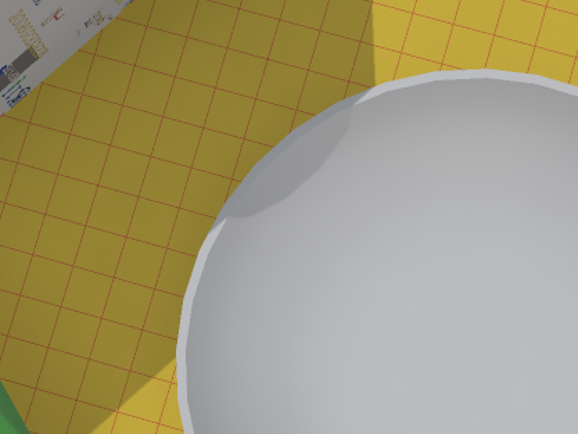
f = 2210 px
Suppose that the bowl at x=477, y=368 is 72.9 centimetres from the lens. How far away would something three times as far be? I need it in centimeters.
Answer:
218.7 centimetres
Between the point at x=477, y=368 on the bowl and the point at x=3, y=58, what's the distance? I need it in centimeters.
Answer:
about 18.4 centimetres
